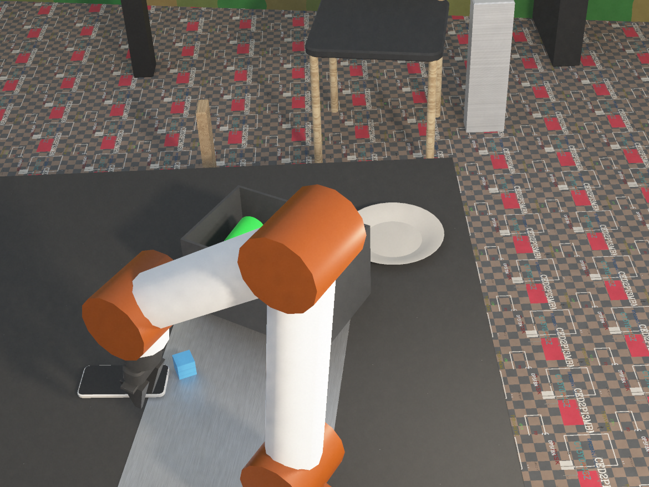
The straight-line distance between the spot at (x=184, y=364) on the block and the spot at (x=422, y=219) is 0.65 meters.
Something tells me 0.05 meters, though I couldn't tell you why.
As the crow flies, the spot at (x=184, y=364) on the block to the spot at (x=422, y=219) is 0.65 meters.
